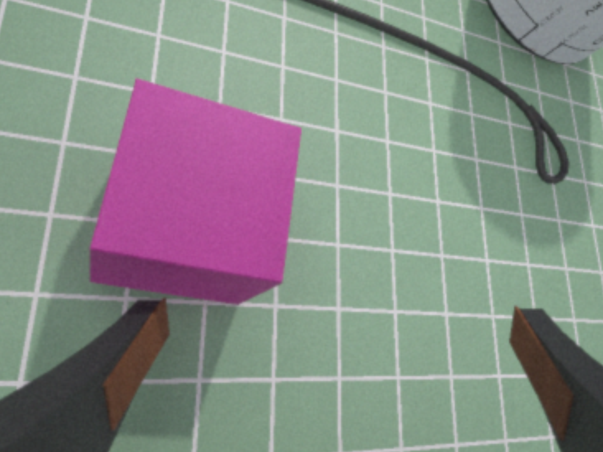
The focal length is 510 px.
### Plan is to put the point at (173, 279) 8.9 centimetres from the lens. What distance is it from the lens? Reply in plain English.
The distance between the lens and the point at (173, 279) is 12 centimetres.

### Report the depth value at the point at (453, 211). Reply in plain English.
The z-distance from the camera to the point at (453, 211) is 18.4 centimetres.

